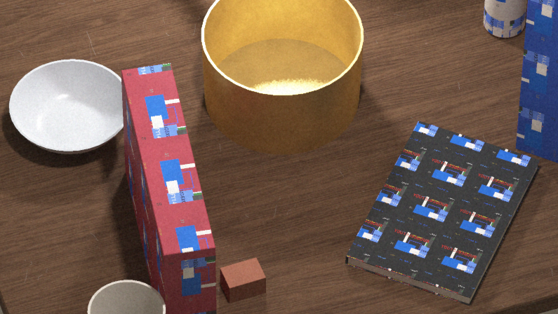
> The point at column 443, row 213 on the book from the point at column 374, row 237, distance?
~0.09 m
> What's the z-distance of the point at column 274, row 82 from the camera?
~4.59 m
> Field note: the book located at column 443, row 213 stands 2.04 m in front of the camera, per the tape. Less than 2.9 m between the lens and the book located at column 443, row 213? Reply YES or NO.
YES
